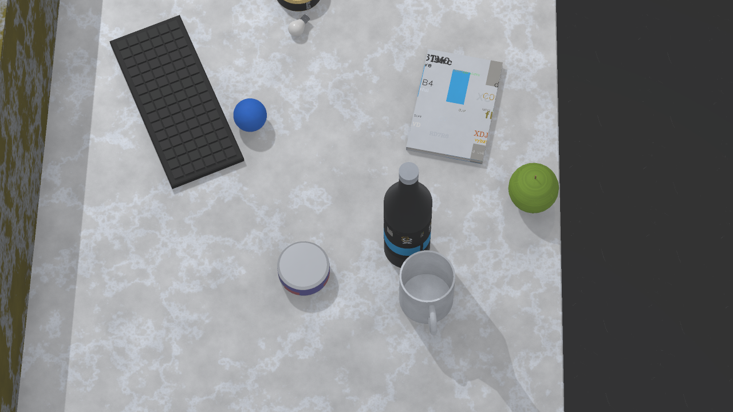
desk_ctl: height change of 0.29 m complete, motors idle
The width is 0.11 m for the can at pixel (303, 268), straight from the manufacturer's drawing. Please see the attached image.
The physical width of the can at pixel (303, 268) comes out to 0.11 m.
